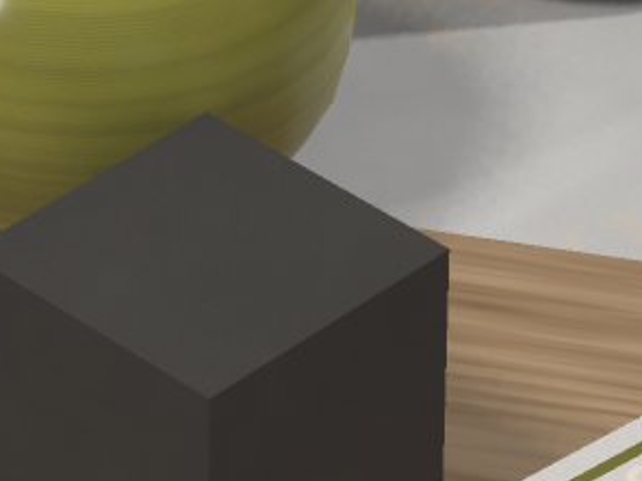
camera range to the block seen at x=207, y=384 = 743 millimeters
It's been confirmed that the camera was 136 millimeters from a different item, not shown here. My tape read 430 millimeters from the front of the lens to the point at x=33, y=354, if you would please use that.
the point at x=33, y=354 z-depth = 430 millimeters
